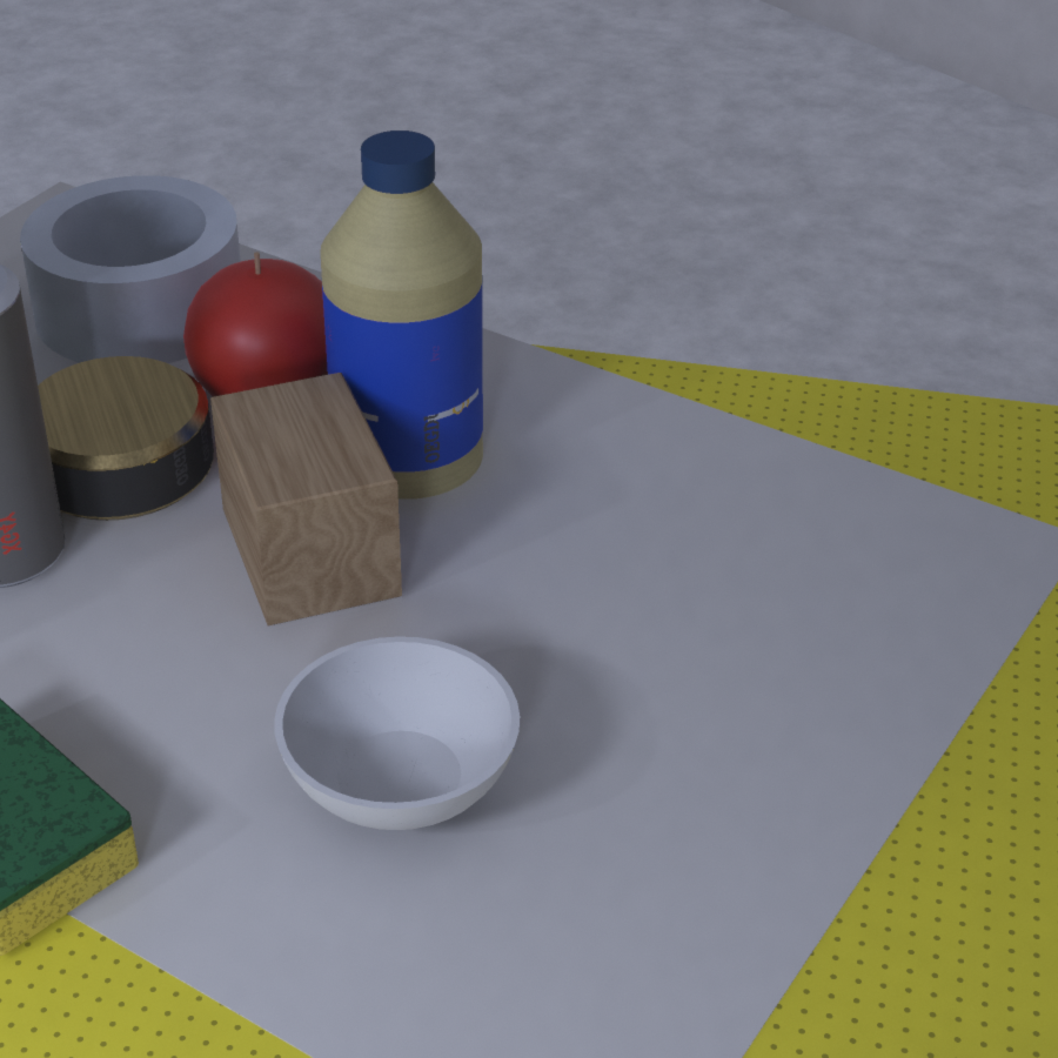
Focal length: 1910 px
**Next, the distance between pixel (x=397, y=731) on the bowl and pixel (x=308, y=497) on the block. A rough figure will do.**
Pixel (x=397, y=731) on the bowl and pixel (x=308, y=497) on the block are 10cm apart.

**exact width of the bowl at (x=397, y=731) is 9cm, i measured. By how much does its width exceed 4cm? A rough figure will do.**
That comes to 5cm.

